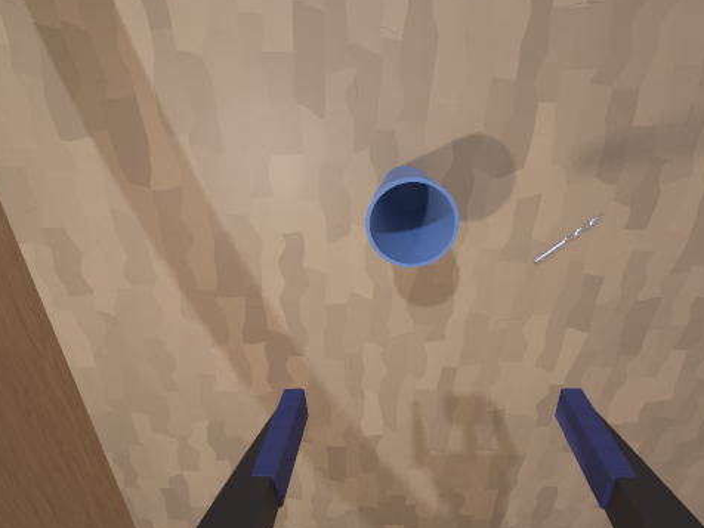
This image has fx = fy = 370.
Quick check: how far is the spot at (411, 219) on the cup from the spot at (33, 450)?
Approximately 211 cm.
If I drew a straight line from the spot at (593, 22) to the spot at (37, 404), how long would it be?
I'd say 206 cm.
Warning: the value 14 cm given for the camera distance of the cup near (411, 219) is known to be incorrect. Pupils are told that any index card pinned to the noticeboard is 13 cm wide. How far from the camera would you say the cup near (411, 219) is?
Roughly 34 cm from the viewpoint.
